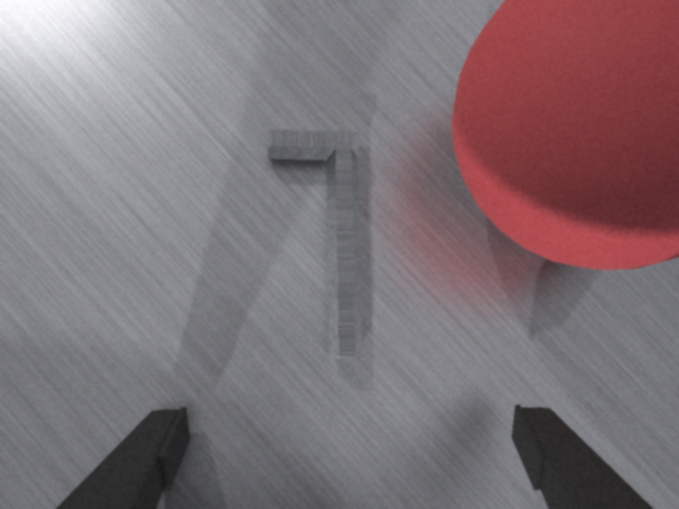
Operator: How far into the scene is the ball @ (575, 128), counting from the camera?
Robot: In camera coordinates, the ball @ (575, 128) has a depth of 3.2 inches.
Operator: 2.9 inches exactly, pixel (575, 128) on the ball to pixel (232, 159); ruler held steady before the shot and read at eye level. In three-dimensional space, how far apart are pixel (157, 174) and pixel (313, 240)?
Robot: Straight-line distance, pixel (157, 174) to pixel (313, 240): 1.5 inches.
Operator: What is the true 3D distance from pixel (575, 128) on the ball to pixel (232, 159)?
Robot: Measured in 3D, the distance from pixel (575, 128) on the ball to pixel (232, 159) is 2.9 inches.
